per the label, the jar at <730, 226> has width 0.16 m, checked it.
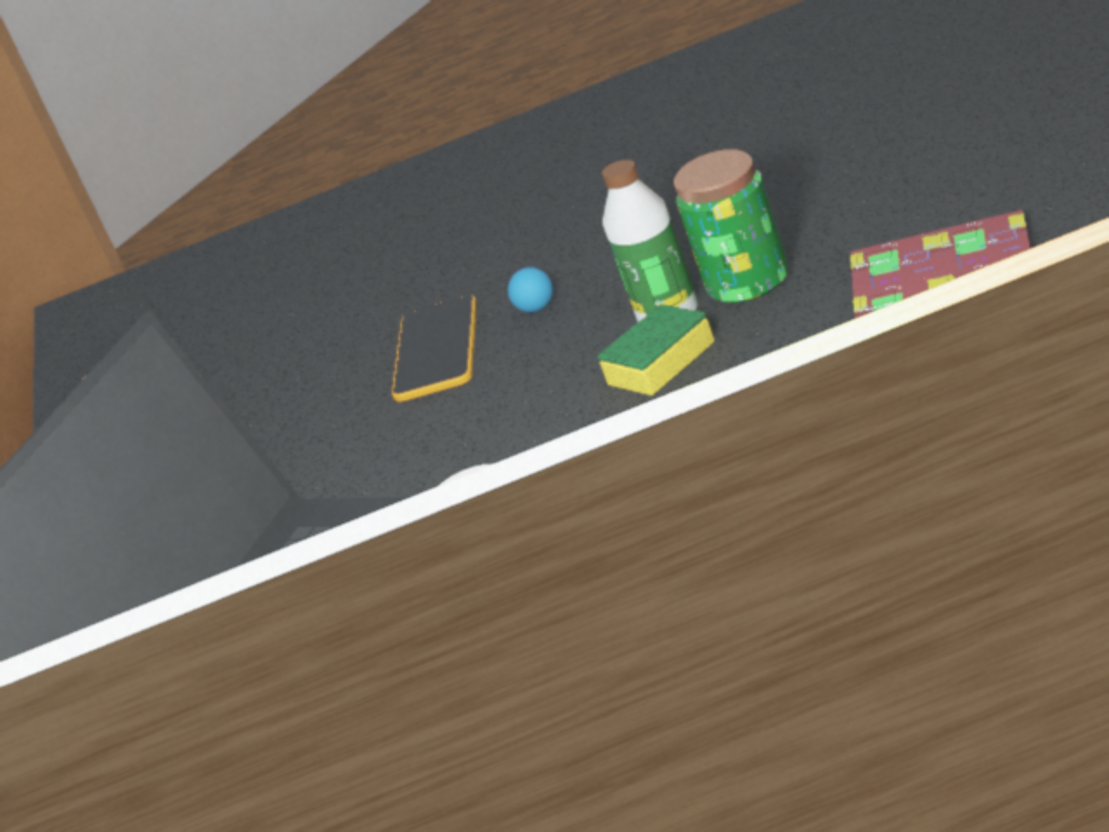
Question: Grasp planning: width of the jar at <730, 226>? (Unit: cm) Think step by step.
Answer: True size ~ 16.0 cm (your figure)
No estimate is needed, so the answer is 16.0 cm.
